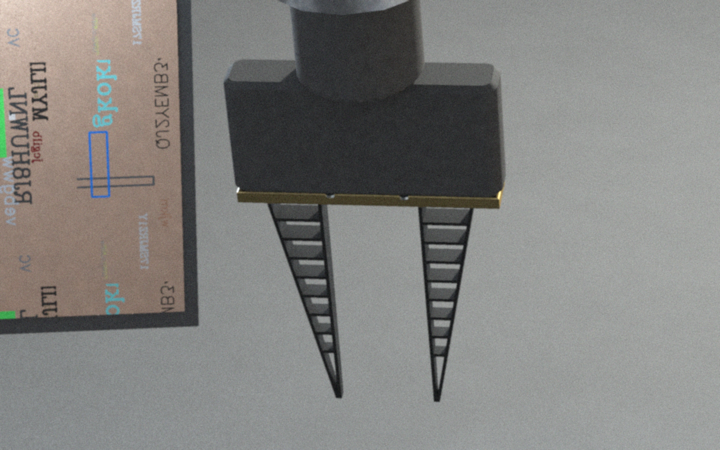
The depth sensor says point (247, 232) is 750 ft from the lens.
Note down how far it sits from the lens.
750 ft can't be right. It looks like about 7.5 ft.
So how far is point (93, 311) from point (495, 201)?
approx. 2 ft
